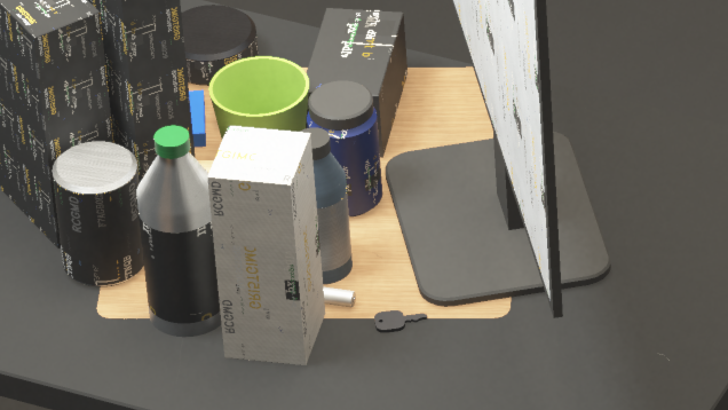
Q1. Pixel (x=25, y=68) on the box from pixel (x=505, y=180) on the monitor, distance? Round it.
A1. Roughly 0.4 m.

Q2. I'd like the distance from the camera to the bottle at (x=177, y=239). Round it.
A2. That's 5.5 m.

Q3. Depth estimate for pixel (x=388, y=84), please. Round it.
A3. Close to 5.8 m.

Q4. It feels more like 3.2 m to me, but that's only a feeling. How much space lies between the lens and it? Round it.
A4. The camera is 5.8 m from pixel (x=388, y=84).

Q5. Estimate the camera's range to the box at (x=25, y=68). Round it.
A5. It's roughly 5.6 m from the lens.

